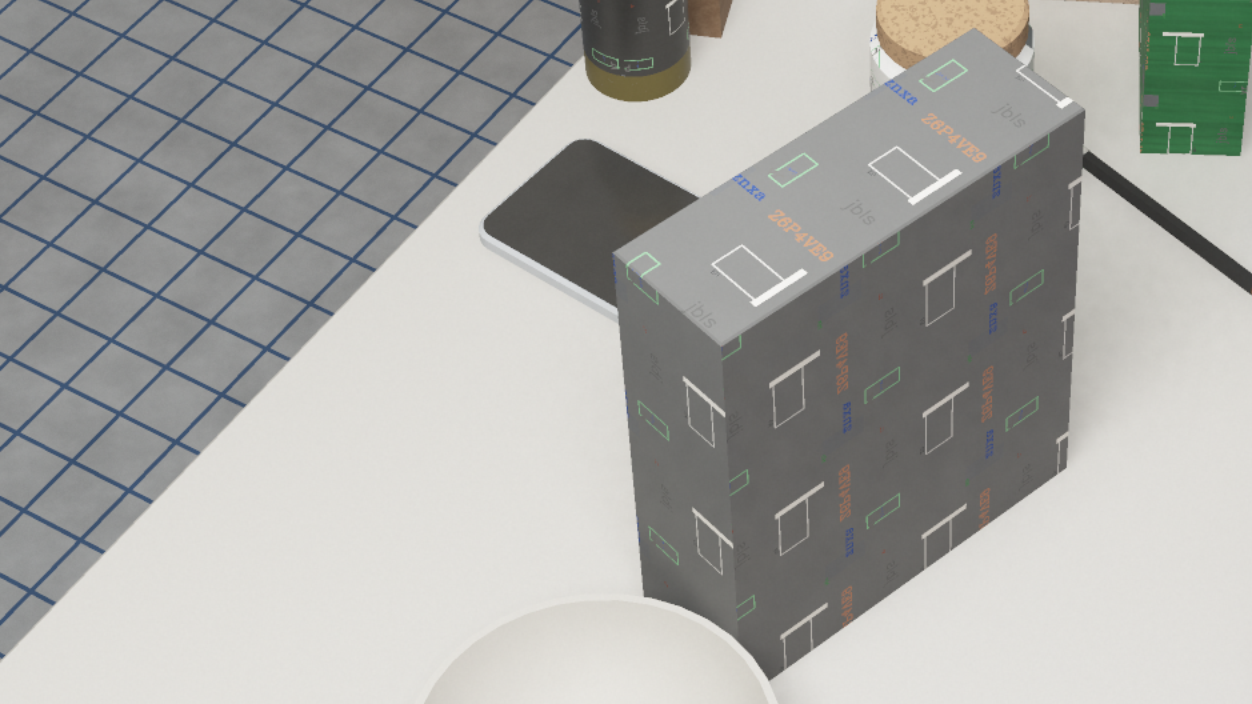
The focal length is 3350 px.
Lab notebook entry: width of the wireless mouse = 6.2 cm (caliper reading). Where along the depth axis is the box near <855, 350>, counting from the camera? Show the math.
True size ≈ 18.7 cm
Edge pixels: (635, 501), (1079, 225)
Apparent size = √((1079 − 635)² + (501 − 225)²) = 523 px
Depth = focal length × true size / apparent size = 3350 × 18.7 / 523 = 119.8 cm
